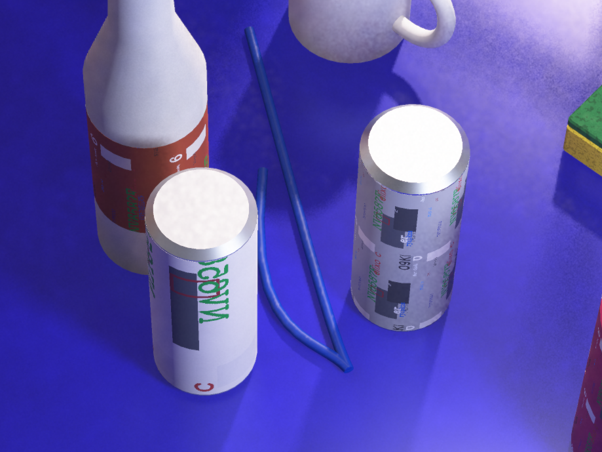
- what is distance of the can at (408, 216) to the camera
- about 117.9cm
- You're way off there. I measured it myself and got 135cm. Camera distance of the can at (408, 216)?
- 135cm
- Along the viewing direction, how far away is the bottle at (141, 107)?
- about 133.9cm
